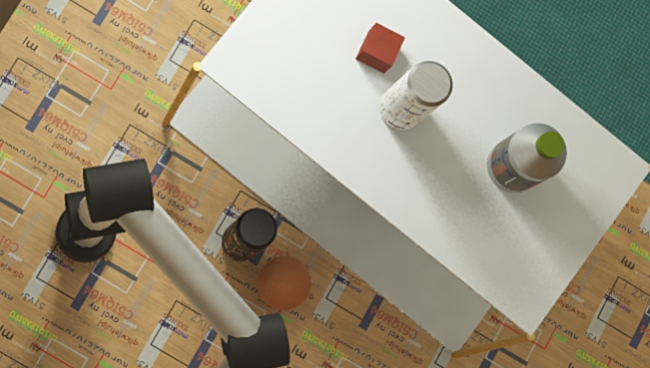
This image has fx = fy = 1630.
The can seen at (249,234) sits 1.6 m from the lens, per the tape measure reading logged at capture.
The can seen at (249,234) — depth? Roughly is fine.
1.6 m
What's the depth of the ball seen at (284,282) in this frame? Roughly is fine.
about 1.6 m
